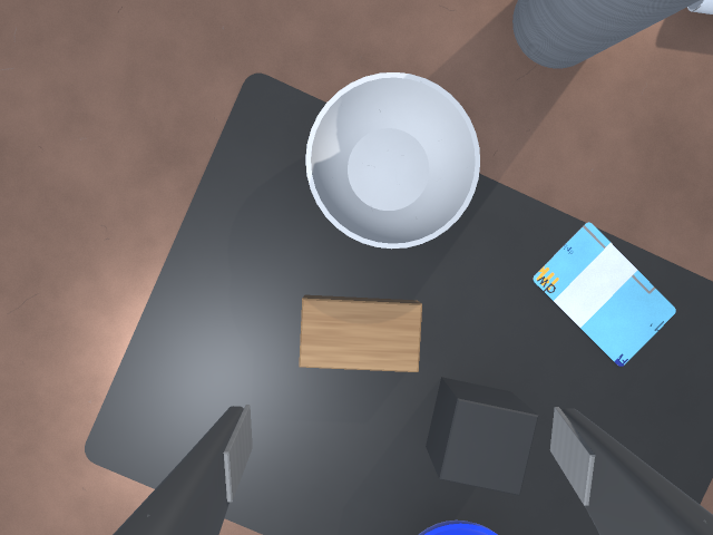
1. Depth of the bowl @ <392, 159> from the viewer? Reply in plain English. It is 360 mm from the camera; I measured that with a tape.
The range from the camera to the bowl @ <392, 159> is 360 mm.
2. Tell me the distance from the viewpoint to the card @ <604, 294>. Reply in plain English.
The card @ <604, 294> is at a depth of 372 mm.
